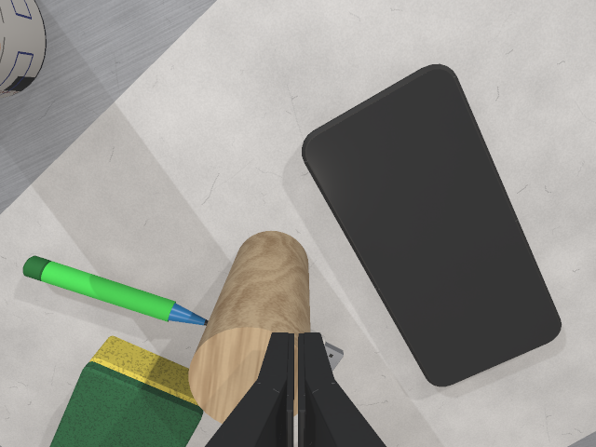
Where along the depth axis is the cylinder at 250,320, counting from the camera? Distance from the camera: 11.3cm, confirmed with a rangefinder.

11.3cm

